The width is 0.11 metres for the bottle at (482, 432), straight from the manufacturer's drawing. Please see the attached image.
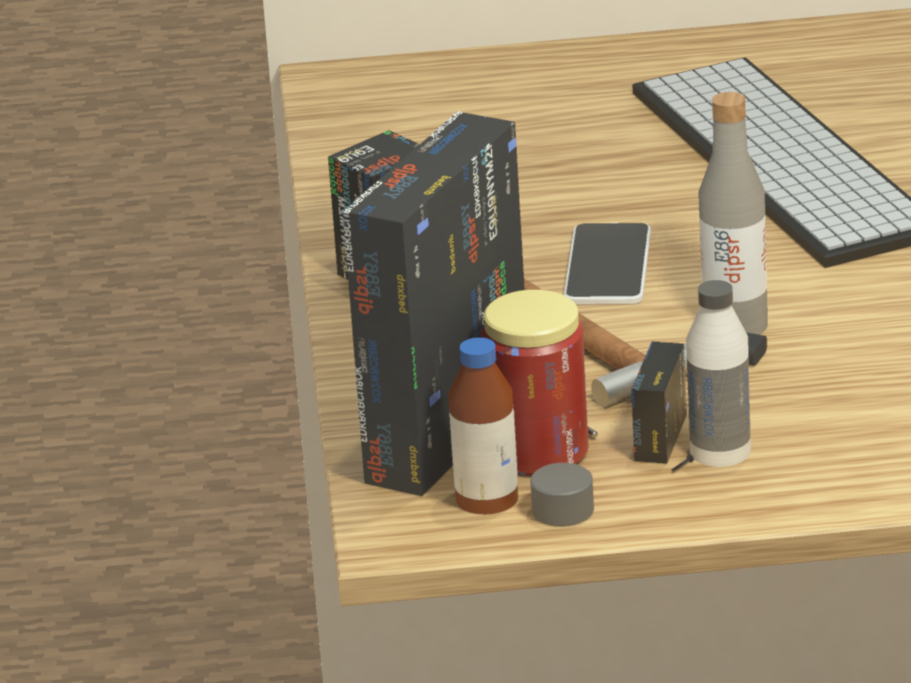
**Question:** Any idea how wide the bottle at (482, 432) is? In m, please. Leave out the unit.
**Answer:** 0.11

